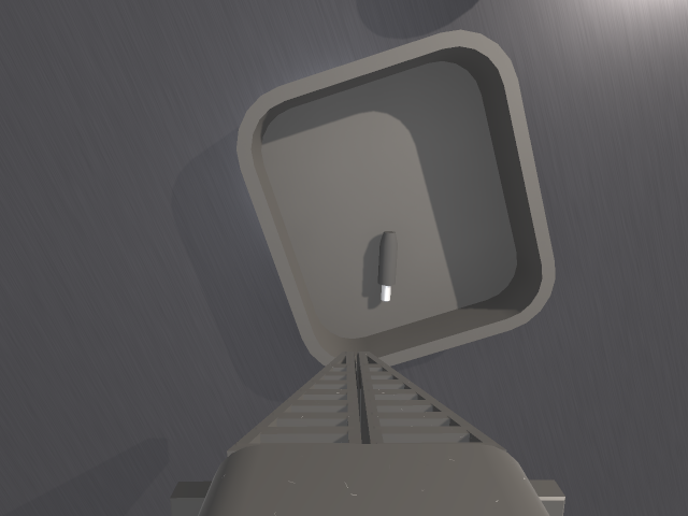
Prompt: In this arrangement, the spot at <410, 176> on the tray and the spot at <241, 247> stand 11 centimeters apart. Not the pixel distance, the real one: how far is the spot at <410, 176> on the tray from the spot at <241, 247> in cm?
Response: 11 centimeters

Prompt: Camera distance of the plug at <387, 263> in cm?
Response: about 25.2 centimeters

